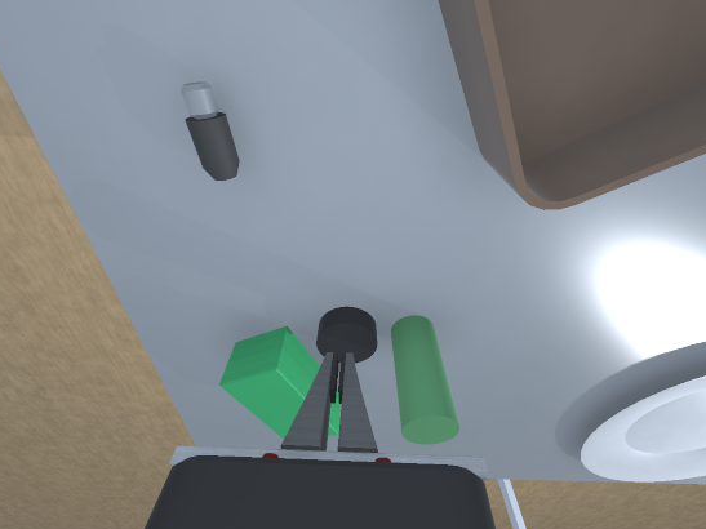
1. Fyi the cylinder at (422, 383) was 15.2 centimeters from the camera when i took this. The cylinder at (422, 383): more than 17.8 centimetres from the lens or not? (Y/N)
N
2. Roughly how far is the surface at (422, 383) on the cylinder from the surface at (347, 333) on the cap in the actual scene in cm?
5
